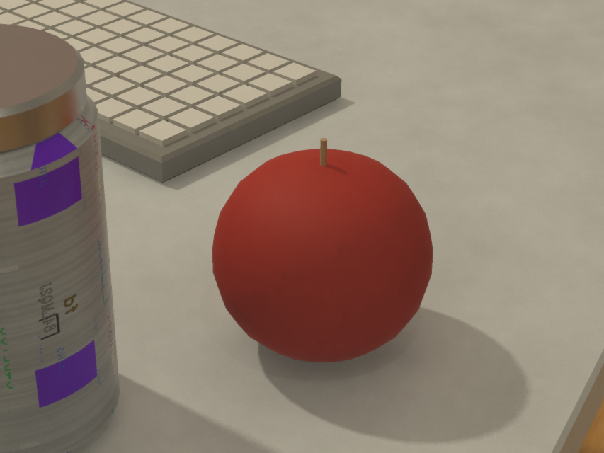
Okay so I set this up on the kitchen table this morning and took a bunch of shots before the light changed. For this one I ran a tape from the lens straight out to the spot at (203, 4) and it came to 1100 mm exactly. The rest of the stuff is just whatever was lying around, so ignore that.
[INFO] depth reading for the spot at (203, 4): 1100 mm.
